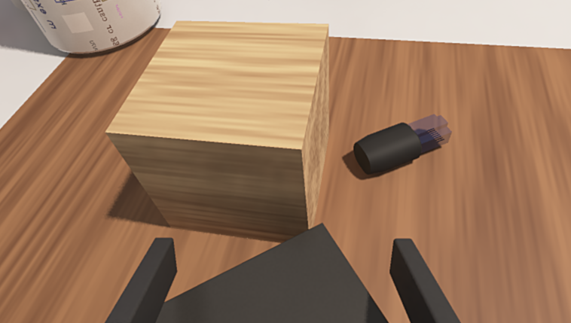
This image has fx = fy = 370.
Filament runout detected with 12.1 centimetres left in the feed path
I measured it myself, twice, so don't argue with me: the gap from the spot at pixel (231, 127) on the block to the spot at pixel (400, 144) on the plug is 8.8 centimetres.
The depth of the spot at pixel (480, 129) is 19.3 centimetres.
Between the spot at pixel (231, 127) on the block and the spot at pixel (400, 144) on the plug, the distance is 8.8 centimetres.
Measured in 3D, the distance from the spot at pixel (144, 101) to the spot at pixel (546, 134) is 18.8 centimetres.
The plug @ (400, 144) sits 17.2 centimetres from the camera.
